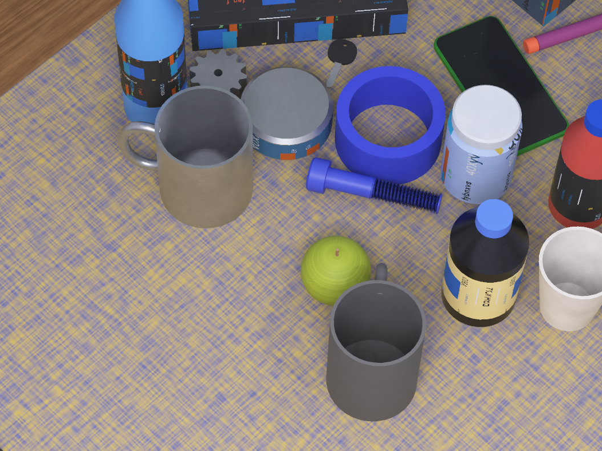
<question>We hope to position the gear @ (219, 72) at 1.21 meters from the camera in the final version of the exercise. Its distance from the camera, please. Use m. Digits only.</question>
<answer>1.88</answer>
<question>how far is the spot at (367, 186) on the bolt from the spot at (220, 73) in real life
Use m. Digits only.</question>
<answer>0.18</answer>
